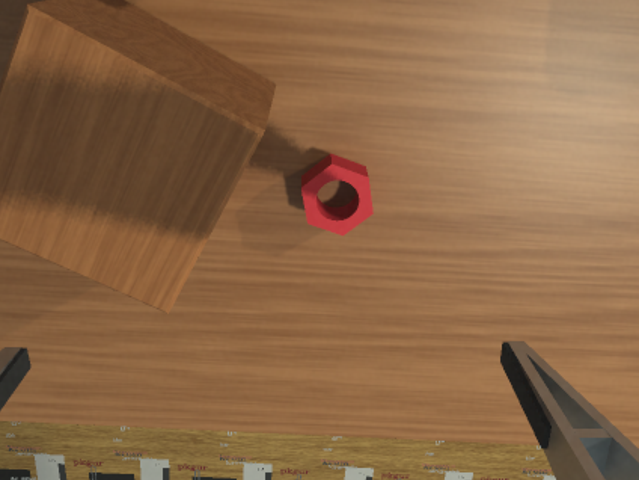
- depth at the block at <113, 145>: 131 mm
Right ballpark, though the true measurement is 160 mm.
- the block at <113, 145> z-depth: 160 mm
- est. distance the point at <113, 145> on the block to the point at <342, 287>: 116 mm
